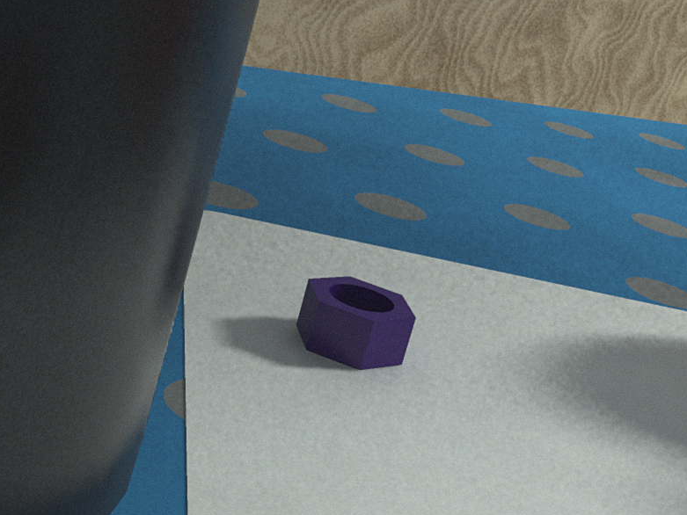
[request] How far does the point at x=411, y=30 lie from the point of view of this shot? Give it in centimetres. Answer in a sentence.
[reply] Measured from the camera, the point at x=411, y=30 is 61.7 cm away.
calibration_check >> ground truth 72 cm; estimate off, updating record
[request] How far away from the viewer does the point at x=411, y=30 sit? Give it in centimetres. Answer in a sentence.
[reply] Measured from the camera, the point at x=411, y=30 is 72 cm away.
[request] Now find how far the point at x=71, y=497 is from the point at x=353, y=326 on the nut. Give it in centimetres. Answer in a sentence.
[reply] As the crow flies, the point at x=353, y=326 on the nut to the point at x=71, y=497 is 11.1 cm.
